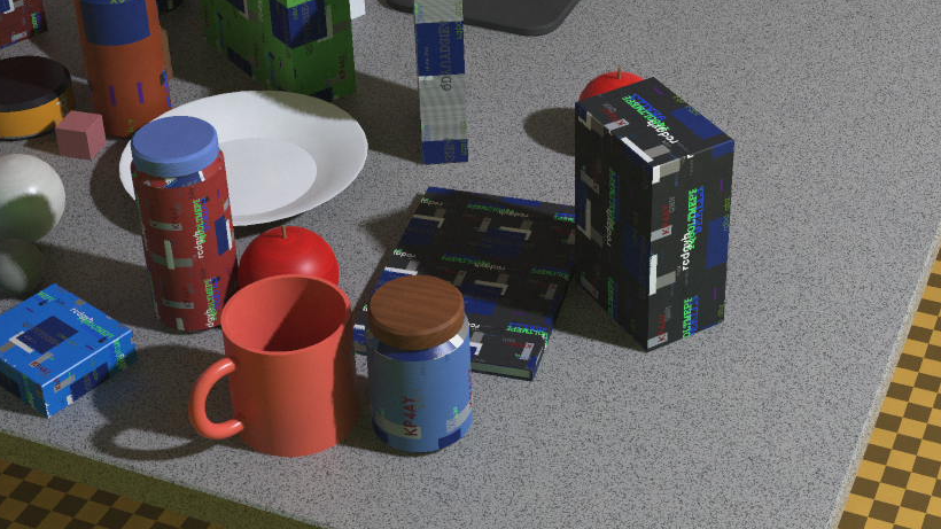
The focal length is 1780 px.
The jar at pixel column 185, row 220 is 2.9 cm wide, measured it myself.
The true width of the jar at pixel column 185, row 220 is 2.9 cm.
